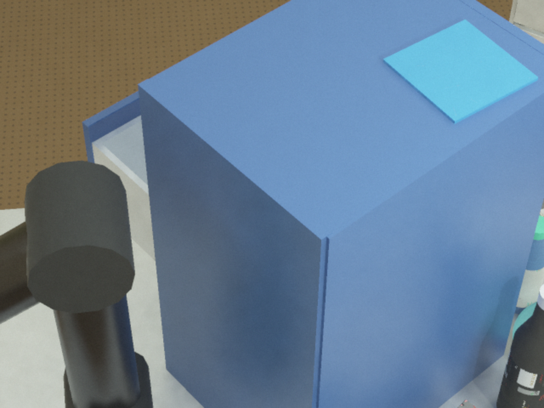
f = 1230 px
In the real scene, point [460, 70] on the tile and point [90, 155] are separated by 0.47 meters, point to point.
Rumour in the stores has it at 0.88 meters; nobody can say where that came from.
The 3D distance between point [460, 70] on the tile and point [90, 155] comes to 0.47 meters.
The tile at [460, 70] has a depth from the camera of 1.21 meters.
